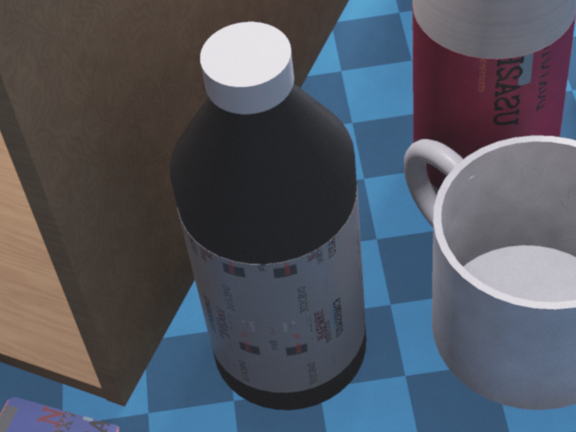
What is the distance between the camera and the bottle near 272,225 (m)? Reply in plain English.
Roughly 0.429 m from the viewpoint.
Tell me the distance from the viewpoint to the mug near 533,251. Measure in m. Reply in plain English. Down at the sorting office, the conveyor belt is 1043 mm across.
Somewhere near 0.562 m.
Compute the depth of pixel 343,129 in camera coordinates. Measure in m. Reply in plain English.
0.451 m, roughly.
